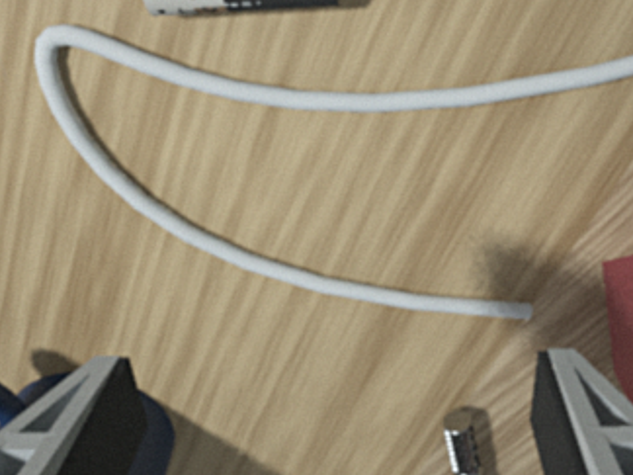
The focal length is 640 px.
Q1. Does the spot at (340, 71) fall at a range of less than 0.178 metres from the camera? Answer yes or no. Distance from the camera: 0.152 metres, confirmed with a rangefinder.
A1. yes

